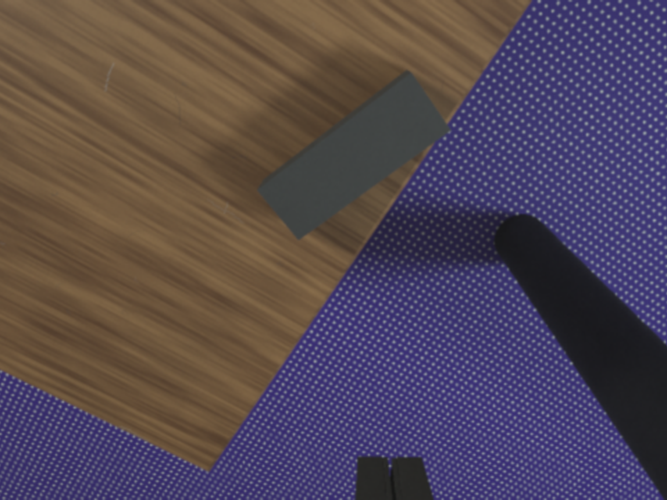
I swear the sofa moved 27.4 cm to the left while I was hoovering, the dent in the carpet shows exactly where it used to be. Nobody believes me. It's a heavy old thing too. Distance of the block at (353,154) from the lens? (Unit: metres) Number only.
0.236

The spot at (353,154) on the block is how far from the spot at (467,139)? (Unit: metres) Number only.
0.74

